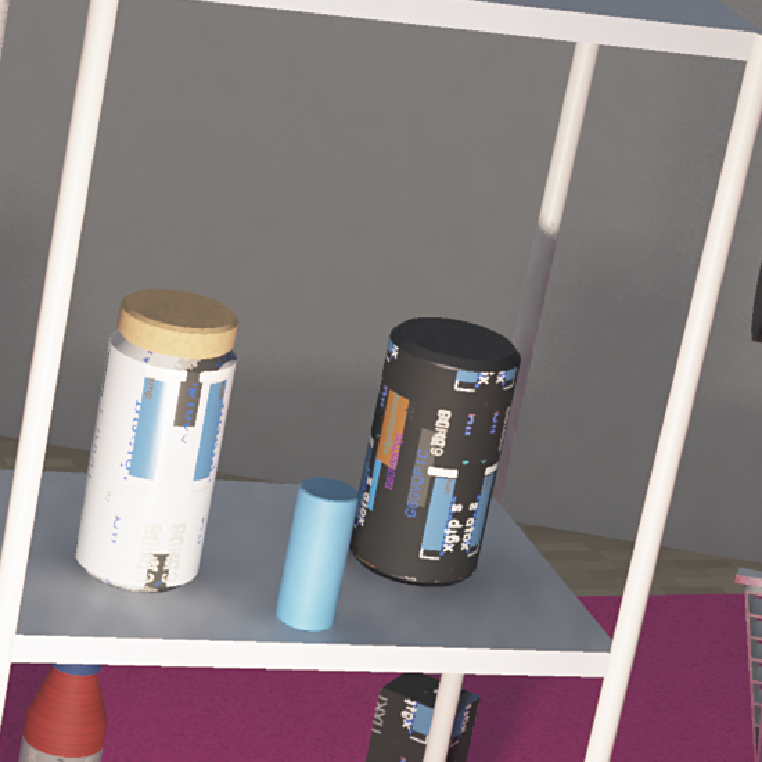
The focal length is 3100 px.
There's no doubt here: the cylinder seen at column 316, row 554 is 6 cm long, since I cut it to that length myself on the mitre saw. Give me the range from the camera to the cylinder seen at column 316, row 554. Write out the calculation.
True span = 6.0 cm (as stated)
Opposite edges: (301, 630), (331, 479)
Span in the image = sqrt((331 - 301)^2 + (630 - 479)^2) = 154 px
Depth = focal length * true span / span in the image = 3100 * 6.0 / 154 = 120.8 cm
